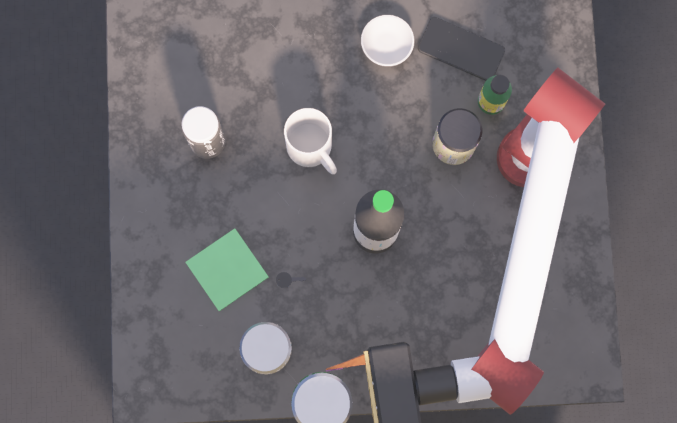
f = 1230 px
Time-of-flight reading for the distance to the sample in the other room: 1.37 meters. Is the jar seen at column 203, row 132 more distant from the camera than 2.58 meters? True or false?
false
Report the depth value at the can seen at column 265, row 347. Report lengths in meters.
2.03
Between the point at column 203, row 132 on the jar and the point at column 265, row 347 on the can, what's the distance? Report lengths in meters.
0.37
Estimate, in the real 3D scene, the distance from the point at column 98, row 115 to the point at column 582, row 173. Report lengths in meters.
1.42
